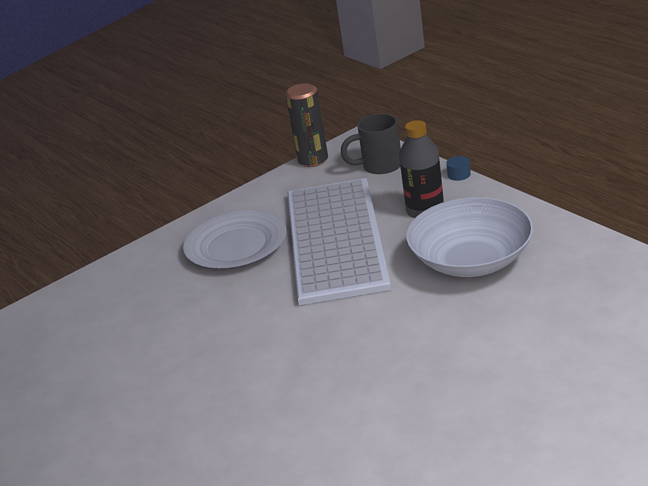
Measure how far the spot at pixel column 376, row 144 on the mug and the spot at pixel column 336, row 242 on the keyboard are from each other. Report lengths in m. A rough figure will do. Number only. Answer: 0.2
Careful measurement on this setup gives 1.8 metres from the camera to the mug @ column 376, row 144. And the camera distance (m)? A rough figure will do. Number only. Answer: 1.8
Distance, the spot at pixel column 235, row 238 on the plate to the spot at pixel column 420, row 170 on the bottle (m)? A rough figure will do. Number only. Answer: 0.3
